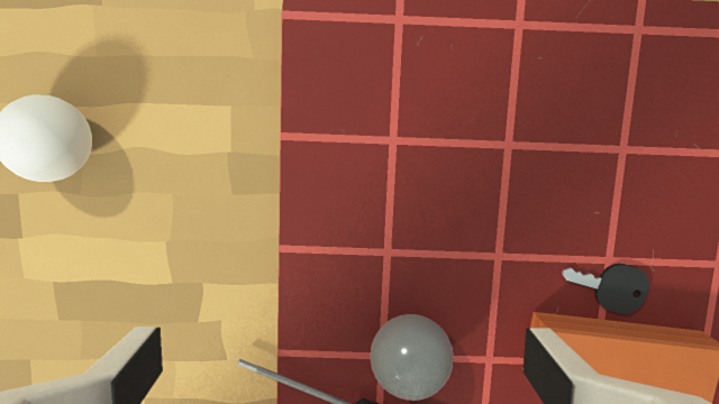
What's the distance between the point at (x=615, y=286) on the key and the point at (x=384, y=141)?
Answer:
0.138 m
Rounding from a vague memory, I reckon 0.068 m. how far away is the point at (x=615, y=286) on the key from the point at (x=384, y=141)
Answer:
0.138 m
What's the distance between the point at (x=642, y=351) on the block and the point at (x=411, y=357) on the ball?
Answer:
0.113 m
